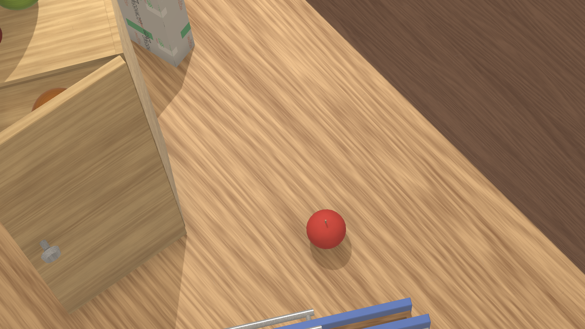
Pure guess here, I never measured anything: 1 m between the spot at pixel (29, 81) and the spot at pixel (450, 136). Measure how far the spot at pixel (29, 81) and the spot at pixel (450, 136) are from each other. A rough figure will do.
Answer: It comes to 1.3 m.
